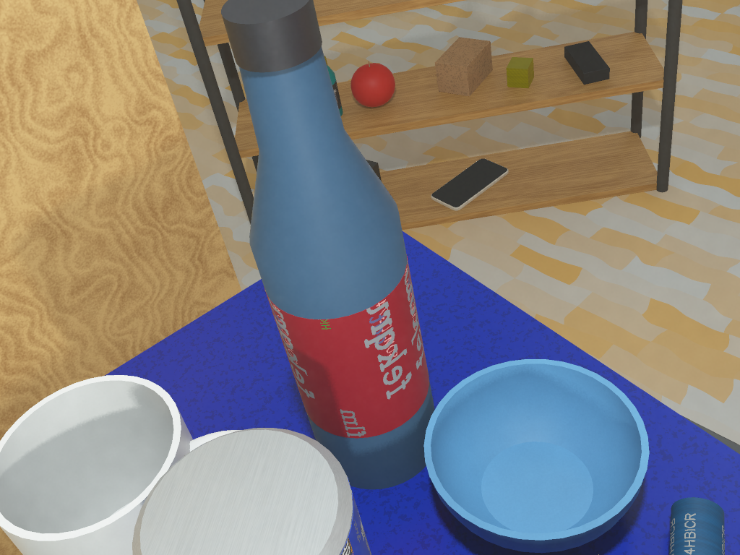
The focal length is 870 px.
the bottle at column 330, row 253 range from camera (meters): 0.317
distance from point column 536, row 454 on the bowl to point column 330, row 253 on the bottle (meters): 0.158
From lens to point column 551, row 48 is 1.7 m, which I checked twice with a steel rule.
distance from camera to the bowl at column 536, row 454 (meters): 0.417
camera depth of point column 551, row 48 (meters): 1.7
